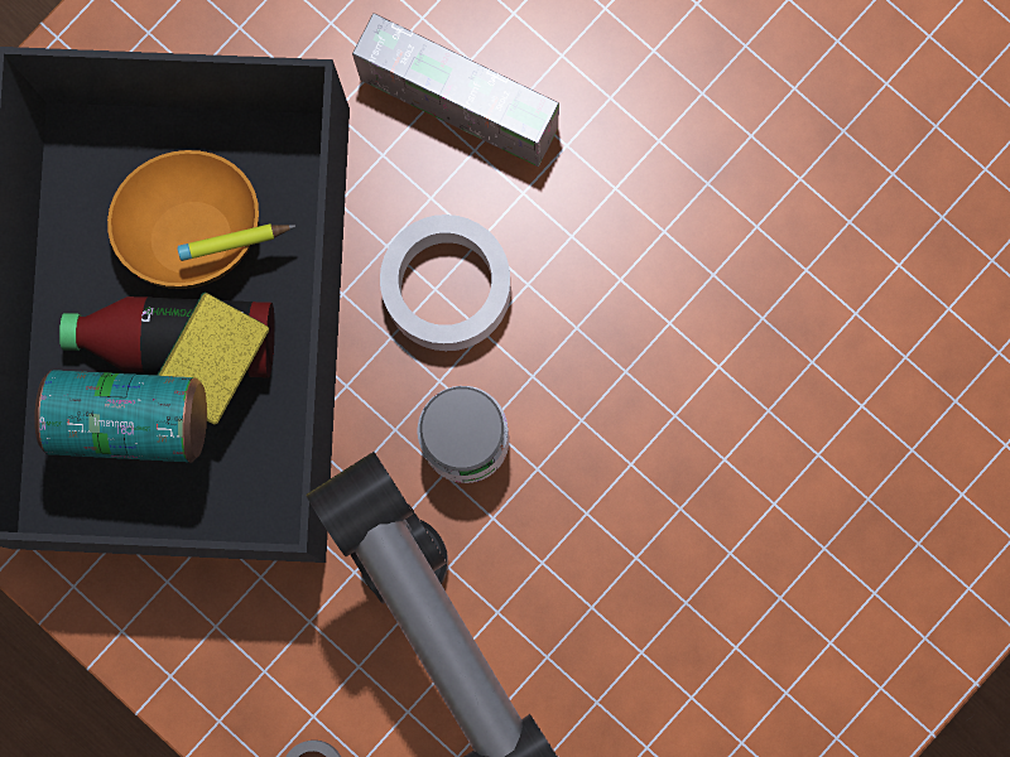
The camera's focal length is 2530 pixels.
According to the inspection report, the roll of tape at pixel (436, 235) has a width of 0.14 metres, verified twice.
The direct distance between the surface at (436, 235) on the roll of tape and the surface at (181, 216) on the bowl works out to 0.29 metres.
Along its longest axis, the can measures 0.17 metres.
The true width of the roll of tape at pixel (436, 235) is 0.14 metres.
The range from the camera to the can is 2.57 metres.
